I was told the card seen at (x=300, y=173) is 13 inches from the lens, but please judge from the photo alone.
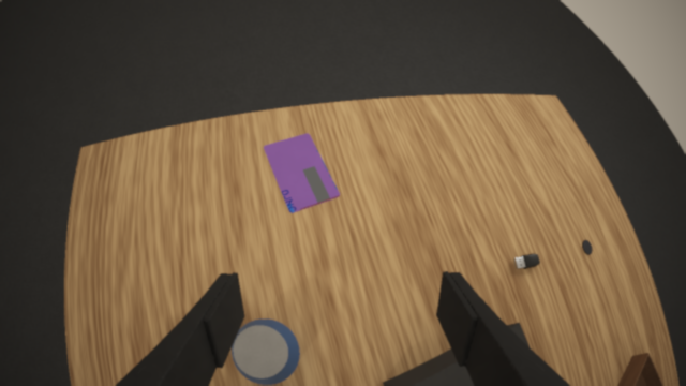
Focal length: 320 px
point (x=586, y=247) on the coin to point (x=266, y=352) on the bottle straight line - 16.1 inches
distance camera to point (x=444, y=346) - 10.1 inches
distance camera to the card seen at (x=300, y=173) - 12.7 inches
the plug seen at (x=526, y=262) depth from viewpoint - 11.8 inches
